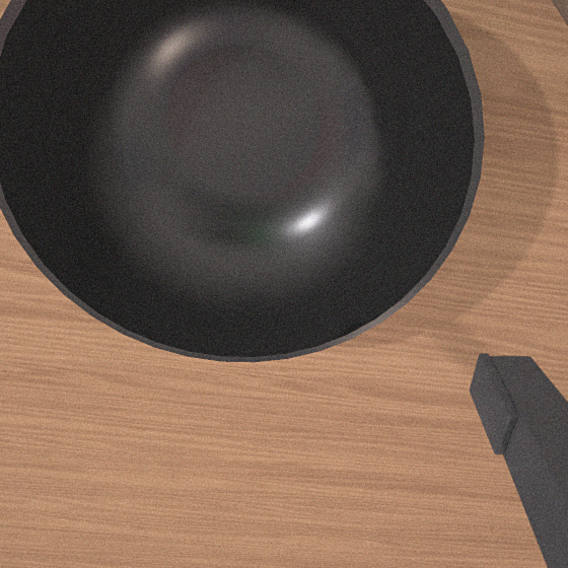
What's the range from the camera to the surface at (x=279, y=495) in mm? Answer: 376 mm
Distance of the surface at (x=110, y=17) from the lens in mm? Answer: 170 mm
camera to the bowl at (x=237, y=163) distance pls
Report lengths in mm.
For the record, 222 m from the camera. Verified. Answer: That 222 m doesn't fit this picture. I'd estimate 222 mm.
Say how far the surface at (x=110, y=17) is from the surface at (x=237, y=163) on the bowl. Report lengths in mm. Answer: 72 mm
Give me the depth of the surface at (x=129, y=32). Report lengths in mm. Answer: 180 mm
